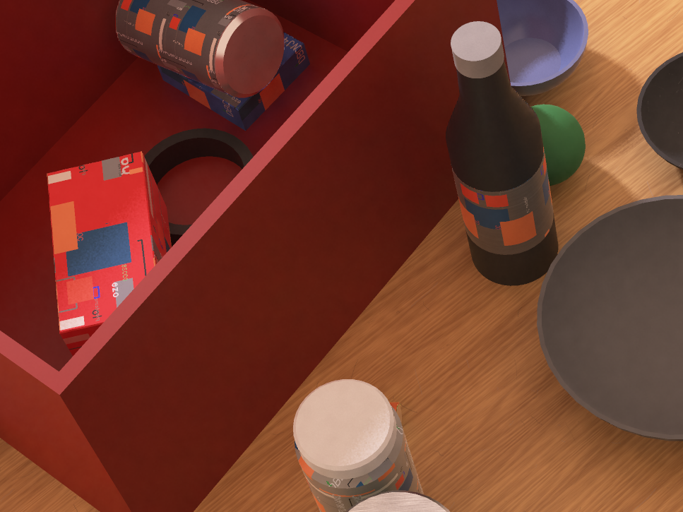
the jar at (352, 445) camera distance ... 1106 millimetres
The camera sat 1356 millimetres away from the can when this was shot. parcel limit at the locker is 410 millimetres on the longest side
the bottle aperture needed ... 58 millimetres
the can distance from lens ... 1356 millimetres
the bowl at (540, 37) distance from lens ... 1417 millimetres
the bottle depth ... 1194 millimetres
